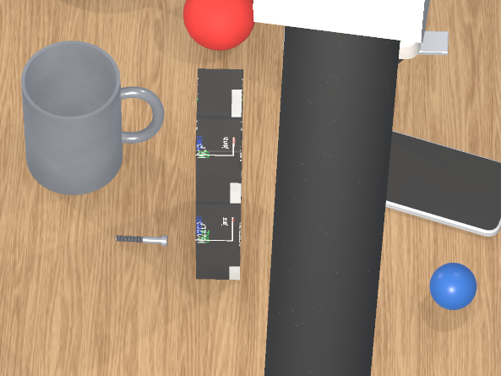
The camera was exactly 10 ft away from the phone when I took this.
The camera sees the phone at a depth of 10 ft.
